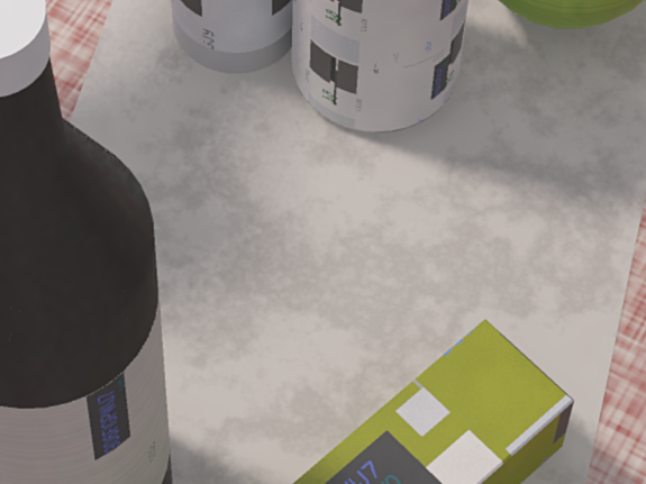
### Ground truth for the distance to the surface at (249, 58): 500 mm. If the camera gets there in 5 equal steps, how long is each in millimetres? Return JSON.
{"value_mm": 100}

